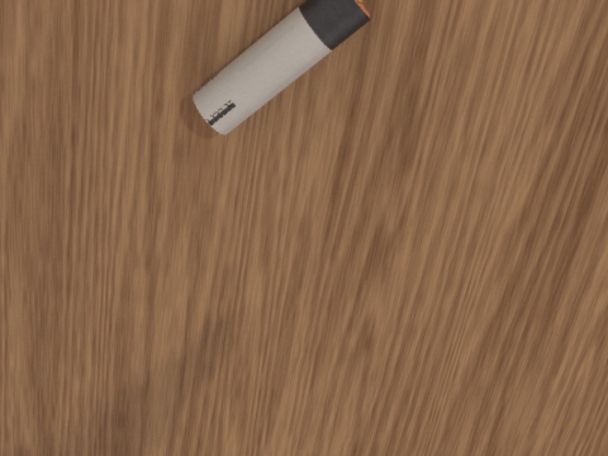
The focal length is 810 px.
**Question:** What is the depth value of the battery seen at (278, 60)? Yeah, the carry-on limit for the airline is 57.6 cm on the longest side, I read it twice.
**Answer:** about 20.8 cm

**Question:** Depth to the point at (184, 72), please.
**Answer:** about 22.4 cm

